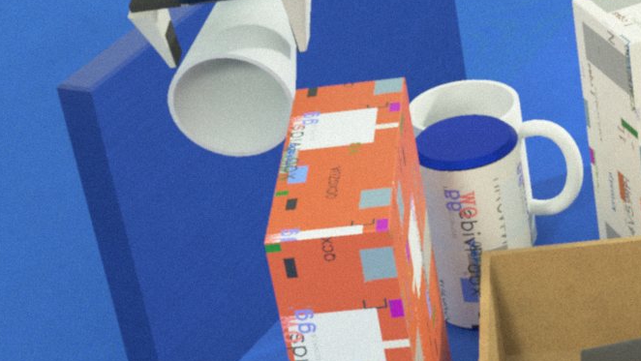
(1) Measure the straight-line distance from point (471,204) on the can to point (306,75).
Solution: About 158.3cm.
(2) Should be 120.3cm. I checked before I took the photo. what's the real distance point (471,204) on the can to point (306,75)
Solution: Based on your figure, 120.3cm.
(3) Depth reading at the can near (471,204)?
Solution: The camera is 89.9cm from the can near (471,204).
